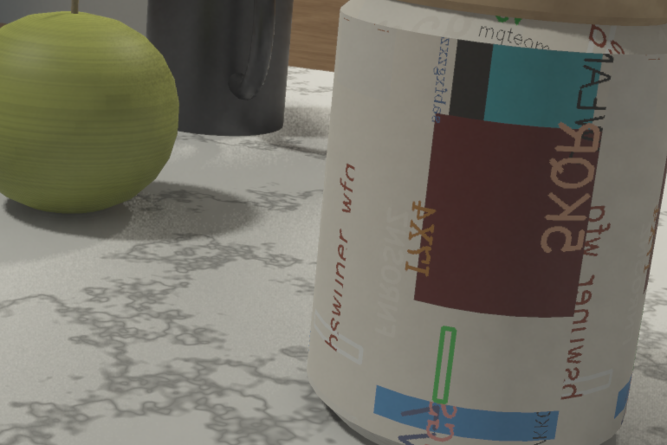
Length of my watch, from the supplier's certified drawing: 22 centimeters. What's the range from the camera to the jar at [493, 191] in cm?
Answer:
22.5 centimetres
